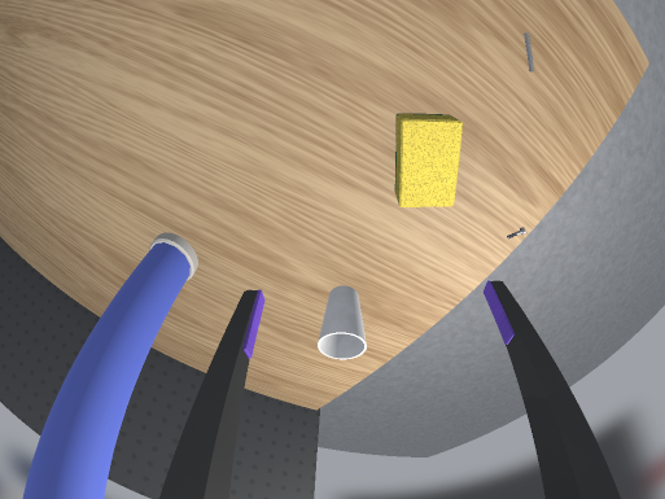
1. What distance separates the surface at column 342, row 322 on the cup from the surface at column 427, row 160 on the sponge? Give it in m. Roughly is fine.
0.23m
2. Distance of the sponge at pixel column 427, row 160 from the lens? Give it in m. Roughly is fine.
0.28m
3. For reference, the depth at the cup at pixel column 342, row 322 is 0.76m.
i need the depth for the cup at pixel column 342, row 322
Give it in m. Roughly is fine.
0.76m
